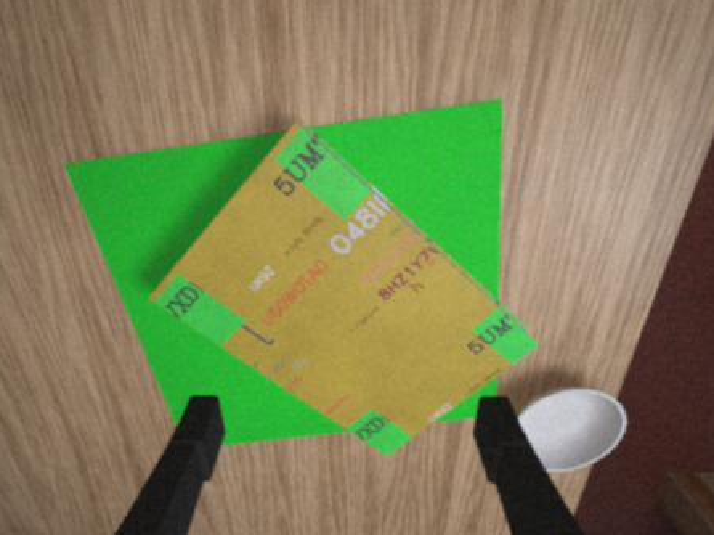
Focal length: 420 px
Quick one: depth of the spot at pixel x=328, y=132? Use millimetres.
Around 250 mm.
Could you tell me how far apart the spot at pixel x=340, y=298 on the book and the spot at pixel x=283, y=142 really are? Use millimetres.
Around 108 mm.
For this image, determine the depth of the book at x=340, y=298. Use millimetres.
Around 281 mm.
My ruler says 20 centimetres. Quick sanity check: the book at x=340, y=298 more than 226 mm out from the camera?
Nope.
